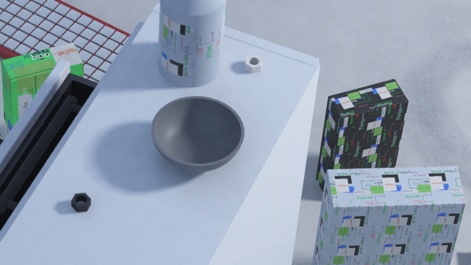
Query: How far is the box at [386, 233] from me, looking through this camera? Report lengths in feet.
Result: Its depth is about 7 feet.
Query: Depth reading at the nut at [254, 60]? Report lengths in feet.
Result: Maybe 5.9 feet.
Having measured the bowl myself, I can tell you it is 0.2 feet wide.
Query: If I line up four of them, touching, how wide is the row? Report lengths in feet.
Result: That comes to 0.8 feet.
